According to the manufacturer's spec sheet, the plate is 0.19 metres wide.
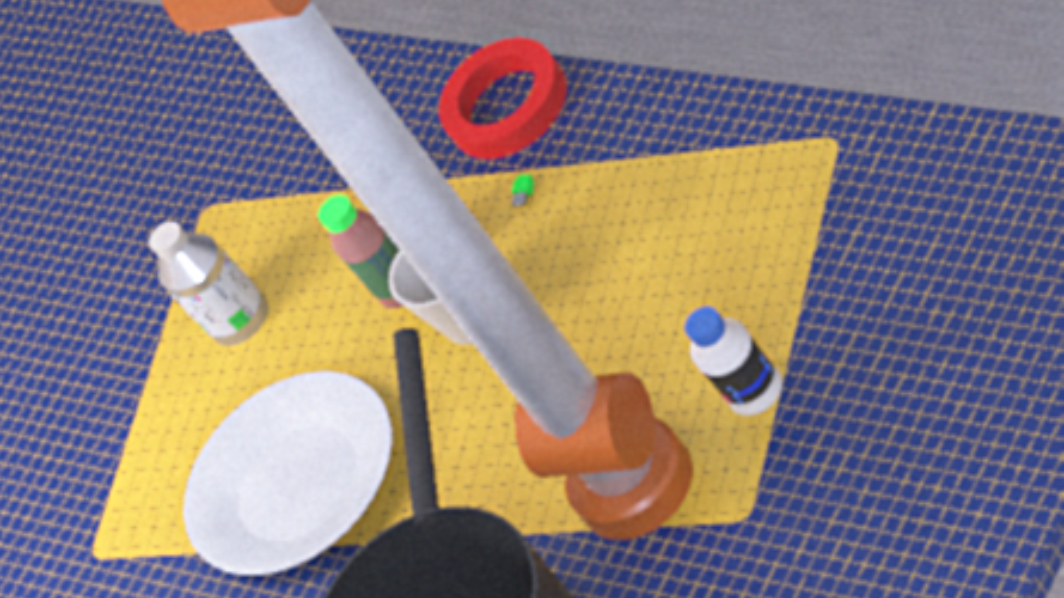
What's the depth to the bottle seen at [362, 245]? approx. 3.71 metres
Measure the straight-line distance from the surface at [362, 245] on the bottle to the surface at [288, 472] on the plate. approx. 0.2 metres
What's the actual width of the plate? 0.19 metres
